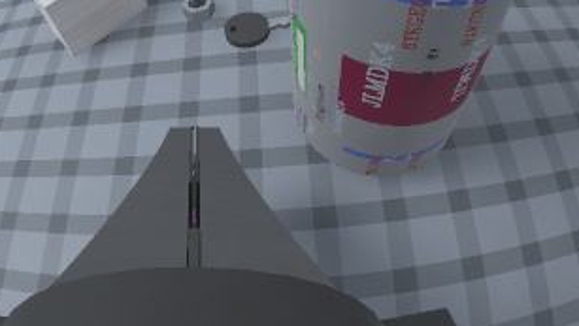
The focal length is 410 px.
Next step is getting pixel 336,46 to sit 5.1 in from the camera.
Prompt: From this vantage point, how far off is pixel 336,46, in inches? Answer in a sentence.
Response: The depth is 4.4 in.

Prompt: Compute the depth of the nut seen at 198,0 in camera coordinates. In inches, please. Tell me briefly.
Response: Estimated at 8.6 in.

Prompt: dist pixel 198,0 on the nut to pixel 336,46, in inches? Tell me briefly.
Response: Straight line: 5.4 in.

